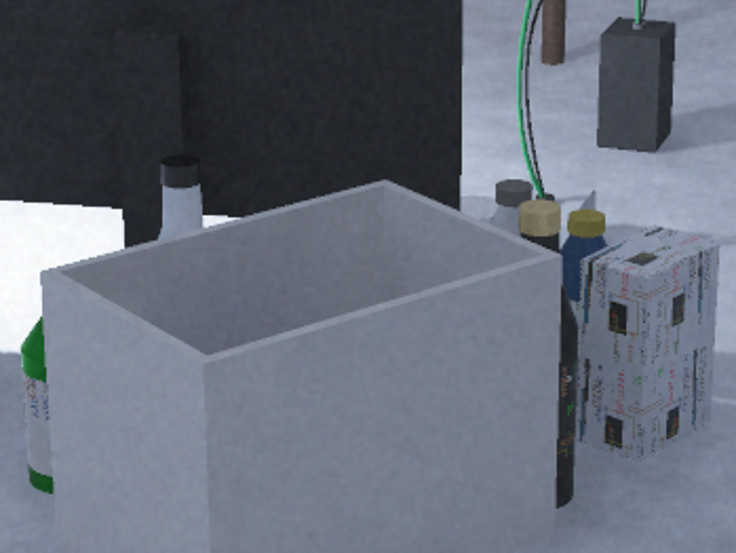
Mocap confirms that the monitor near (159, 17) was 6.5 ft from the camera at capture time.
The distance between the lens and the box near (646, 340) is 5.9 ft.
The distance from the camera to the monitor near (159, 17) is 6.5 ft.
